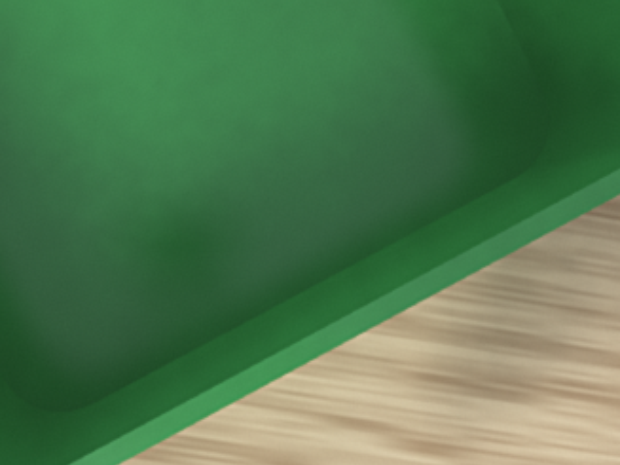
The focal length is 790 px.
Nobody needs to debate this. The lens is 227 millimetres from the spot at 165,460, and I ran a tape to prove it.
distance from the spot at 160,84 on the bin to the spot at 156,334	72 millimetres.
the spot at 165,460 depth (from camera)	227 millimetres.
